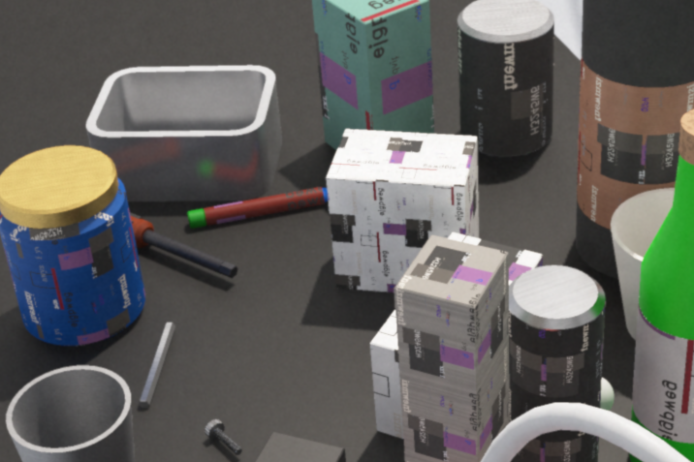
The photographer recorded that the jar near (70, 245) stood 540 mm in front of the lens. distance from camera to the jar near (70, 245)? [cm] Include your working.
Depth ≈ 54.0 cm (given)
So the depth is 54.0 cm.
